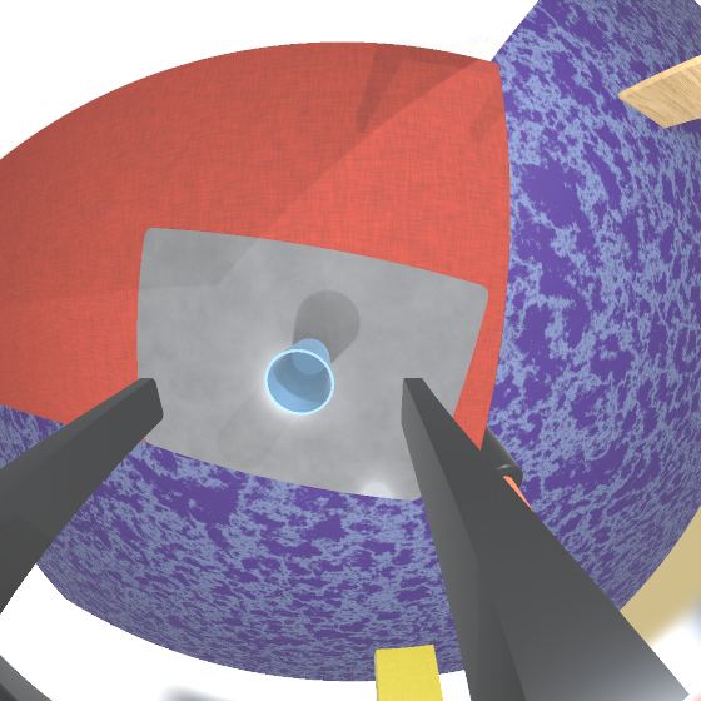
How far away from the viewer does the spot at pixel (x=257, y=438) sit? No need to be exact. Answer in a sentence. Seen from the camera, the spot at pixel (x=257, y=438) lies at a depth of 44 cm.
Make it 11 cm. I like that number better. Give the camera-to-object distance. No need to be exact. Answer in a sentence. Relative to the camera, the spot at pixel (x=257, y=438) sits at a depth of 44 cm.
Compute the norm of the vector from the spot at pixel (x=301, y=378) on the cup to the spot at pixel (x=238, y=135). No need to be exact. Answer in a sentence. From the spot at pixel (x=301, y=378) on the cup to the spot at pixel (x=238, y=135) it is 34 cm.
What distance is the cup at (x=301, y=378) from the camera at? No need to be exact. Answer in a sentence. The camera sees the cup at (x=301, y=378) at a depth of 40 cm.
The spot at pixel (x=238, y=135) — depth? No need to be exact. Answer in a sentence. The spot at pixel (x=238, y=135) is at a depth of 33 cm.
